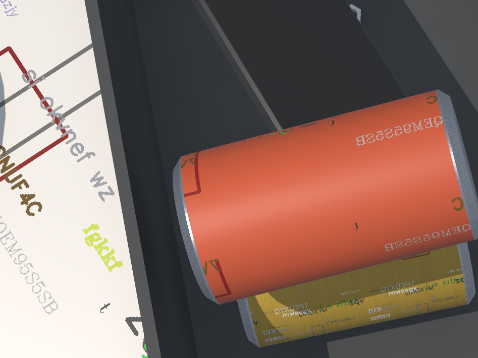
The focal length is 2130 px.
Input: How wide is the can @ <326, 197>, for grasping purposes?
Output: about 0.065 meters
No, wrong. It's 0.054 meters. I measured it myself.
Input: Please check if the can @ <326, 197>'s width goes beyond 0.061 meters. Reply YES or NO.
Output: NO
